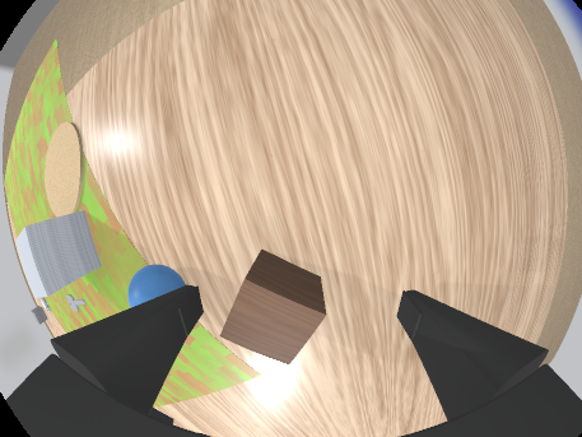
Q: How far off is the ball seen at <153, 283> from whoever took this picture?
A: 0.103m
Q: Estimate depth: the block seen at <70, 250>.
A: 0.112m
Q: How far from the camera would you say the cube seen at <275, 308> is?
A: 0.092m
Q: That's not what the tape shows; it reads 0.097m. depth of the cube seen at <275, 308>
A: 0.097m
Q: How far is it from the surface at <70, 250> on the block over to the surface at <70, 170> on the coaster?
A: 0.08m
